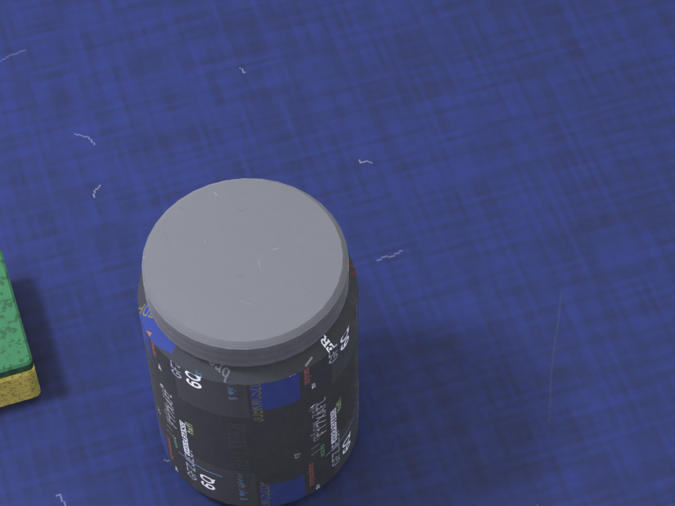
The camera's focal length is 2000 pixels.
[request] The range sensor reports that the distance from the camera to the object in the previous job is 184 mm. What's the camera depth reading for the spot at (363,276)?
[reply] 832 mm
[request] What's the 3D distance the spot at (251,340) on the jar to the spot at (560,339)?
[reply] 183 mm
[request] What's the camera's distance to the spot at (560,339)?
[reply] 813 mm
